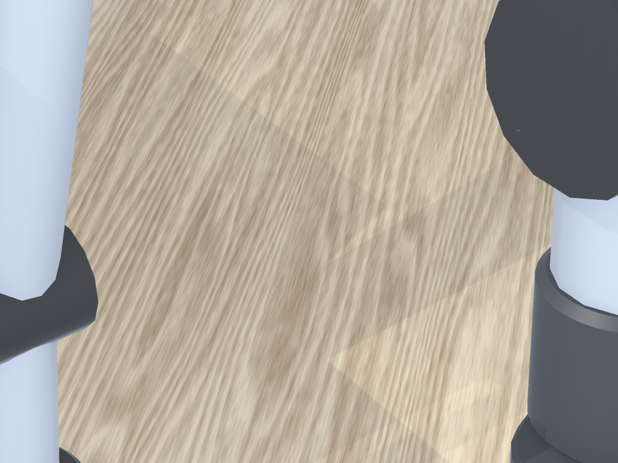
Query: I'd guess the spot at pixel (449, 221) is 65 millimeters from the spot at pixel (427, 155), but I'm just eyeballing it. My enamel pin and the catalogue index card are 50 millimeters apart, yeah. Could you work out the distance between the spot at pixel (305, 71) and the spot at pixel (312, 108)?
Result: 57 millimeters.
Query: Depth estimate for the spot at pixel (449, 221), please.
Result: 1250 millimeters.
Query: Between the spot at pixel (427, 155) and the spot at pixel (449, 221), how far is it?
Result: 85 millimeters.
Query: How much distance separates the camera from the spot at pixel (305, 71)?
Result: 1409 millimeters.
